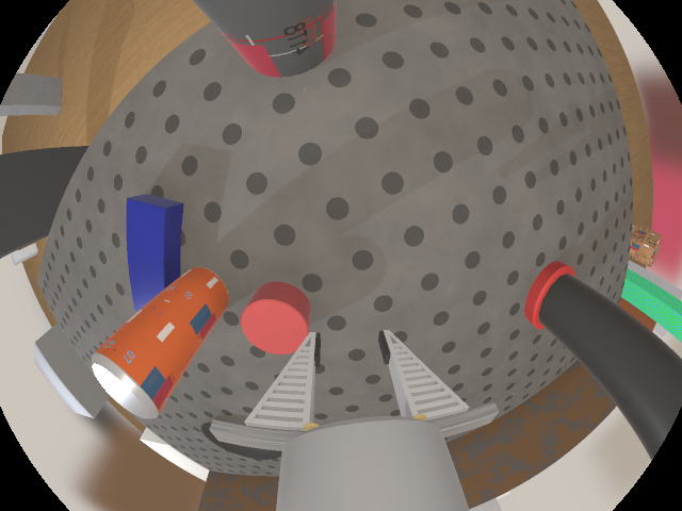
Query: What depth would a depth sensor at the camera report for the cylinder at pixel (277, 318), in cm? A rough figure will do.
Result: 17
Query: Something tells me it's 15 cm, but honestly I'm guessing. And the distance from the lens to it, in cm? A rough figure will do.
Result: 17
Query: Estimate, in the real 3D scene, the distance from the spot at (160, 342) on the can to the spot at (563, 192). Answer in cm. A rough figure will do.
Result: 39
